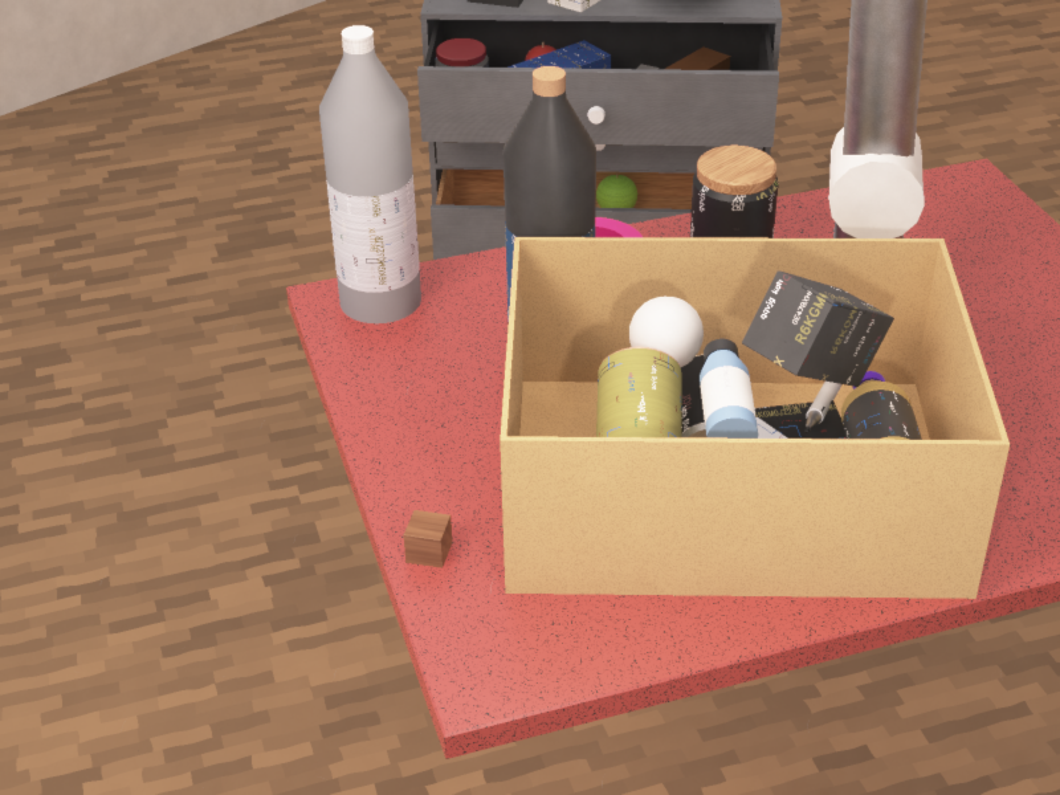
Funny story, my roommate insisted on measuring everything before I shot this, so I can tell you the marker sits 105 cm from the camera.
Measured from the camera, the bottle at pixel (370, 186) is 117 cm away.
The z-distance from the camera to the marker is 105 cm.
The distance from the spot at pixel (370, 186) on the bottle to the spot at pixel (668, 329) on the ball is 27 cm.
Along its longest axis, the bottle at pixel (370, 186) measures 23 cm.
